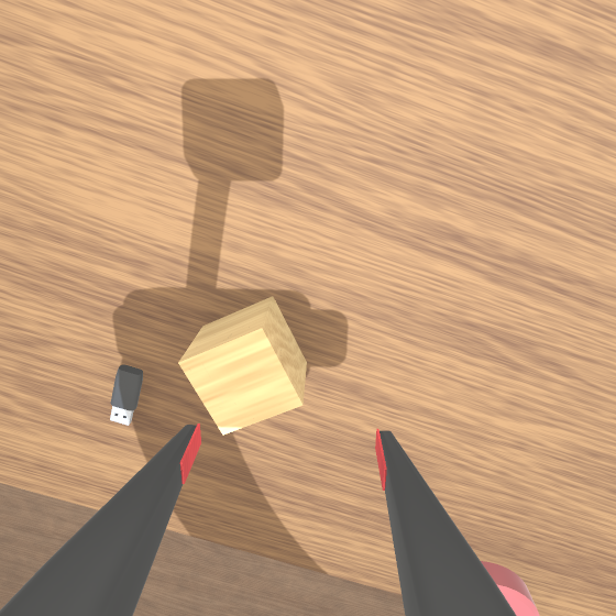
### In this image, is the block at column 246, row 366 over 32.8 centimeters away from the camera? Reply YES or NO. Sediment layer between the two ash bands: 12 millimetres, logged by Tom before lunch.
NO

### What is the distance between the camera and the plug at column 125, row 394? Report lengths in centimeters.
26.5 centimeters

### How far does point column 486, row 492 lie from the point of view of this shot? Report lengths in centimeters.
29 centimeters

